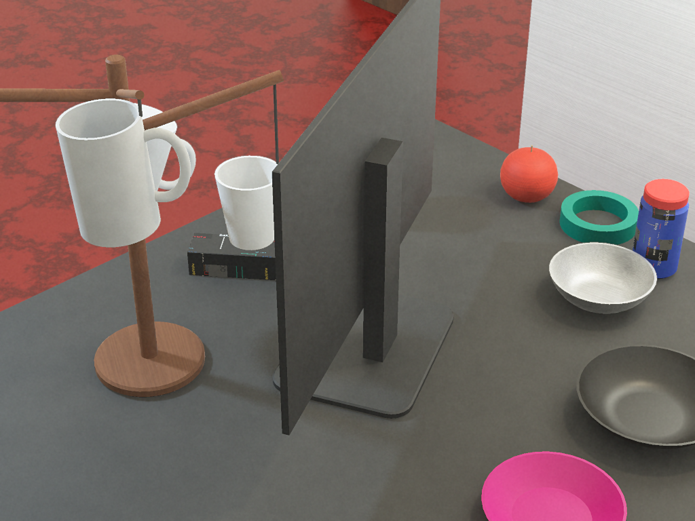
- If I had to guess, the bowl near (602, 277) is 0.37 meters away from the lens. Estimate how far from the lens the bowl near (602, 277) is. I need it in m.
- 1.61 meters
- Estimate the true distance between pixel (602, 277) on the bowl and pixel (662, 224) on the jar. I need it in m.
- 0.11 meters
